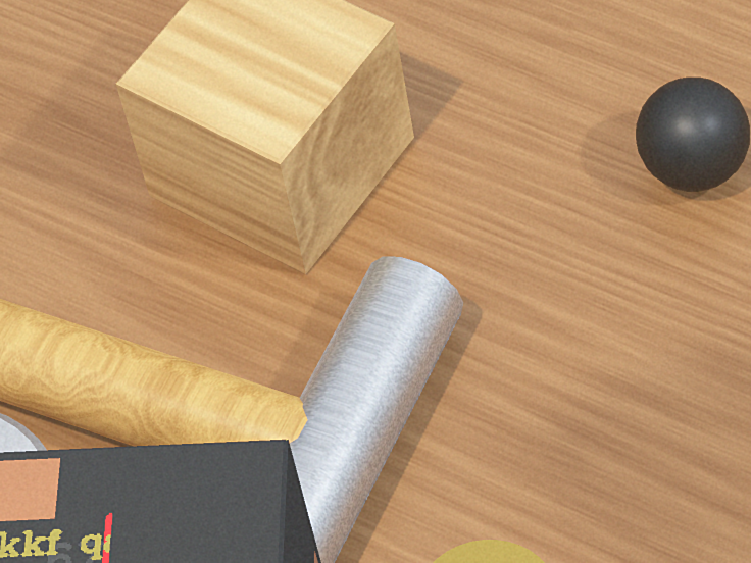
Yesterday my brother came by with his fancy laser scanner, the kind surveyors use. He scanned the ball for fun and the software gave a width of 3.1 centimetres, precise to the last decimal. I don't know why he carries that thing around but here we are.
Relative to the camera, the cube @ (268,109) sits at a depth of 81.3 centimetres.
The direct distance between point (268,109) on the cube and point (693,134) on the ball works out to 11.5 centimetres.
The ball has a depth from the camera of 83.4 centimetres.
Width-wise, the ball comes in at 3.1 centimetres.
